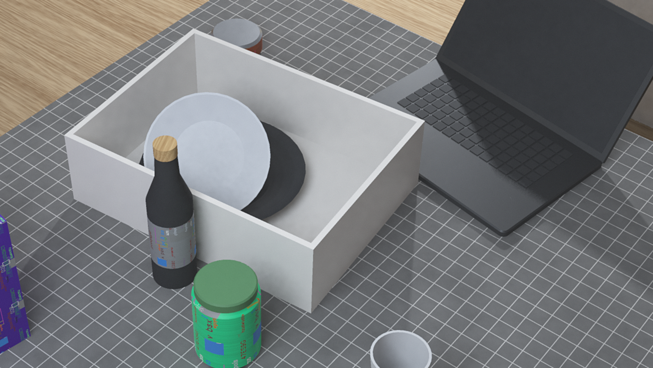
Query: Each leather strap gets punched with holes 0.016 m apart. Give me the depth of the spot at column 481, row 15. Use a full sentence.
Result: The distance between the lens and the spot at column 481, row 15 is 1.92 m.
